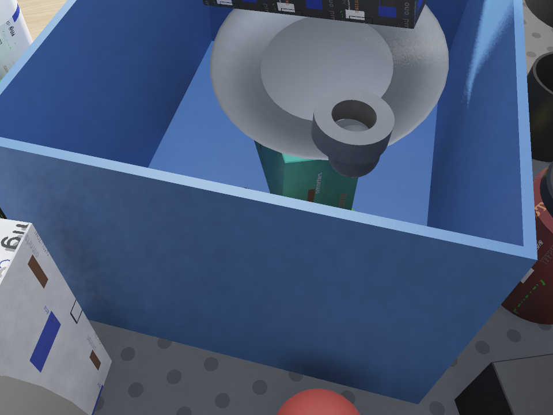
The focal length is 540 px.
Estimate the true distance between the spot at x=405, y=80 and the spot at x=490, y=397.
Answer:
~10.2 inches
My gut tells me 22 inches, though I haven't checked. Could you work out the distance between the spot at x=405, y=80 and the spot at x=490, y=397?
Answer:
Approximately 10.2 inches.
